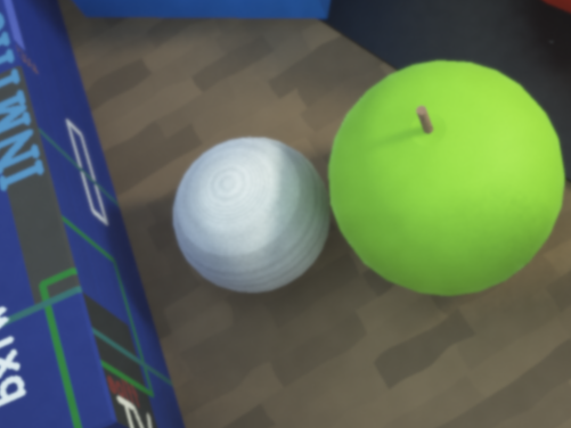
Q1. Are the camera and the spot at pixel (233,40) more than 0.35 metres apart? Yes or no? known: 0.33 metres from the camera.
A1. no

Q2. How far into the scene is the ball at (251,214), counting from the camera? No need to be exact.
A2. The camera sees the ball at (251,214) at a depth of 0.27 metres.

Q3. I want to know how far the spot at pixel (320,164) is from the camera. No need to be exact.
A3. The depth at the spot at pixel (320,164) is 0.31 metres.

